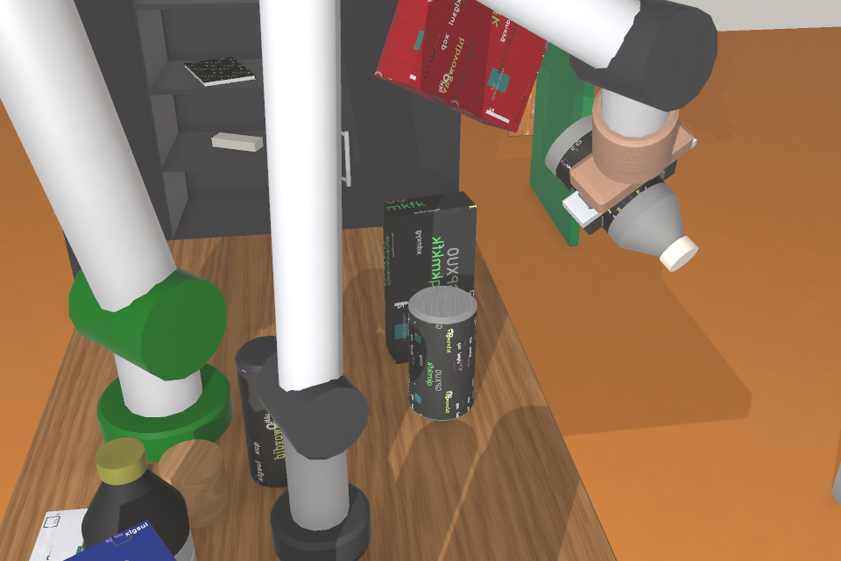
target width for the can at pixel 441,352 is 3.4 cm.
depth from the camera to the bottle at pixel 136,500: 54 cm
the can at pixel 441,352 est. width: 6.4 cm
